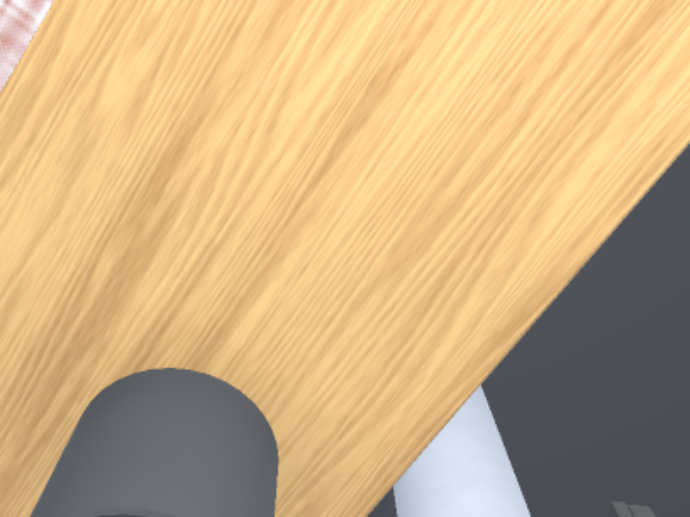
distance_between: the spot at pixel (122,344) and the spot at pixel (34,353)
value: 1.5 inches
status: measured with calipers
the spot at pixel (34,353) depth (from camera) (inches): 13.3
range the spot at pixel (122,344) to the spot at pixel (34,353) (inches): 1.5
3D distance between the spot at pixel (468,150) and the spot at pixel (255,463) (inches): 5.8
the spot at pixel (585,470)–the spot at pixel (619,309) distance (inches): 12.7
